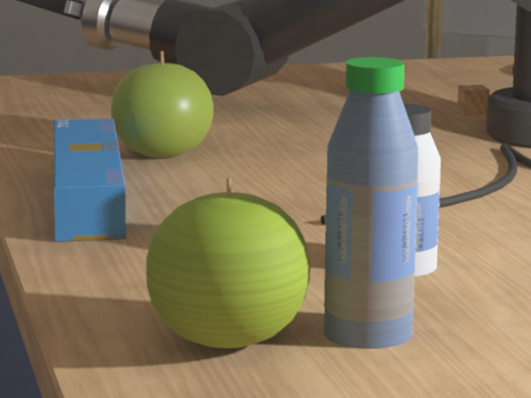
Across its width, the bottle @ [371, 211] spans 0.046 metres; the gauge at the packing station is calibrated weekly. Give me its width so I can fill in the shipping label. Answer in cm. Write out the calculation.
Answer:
Actual size ≈ 4.6 cm (your figure)
There's nothing to calculate: the width is 4.6 cm.
